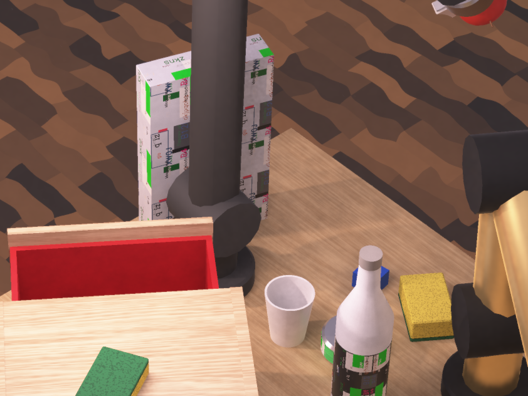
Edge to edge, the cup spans 0.06m.
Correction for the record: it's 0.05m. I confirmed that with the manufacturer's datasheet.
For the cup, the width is 0.05m.
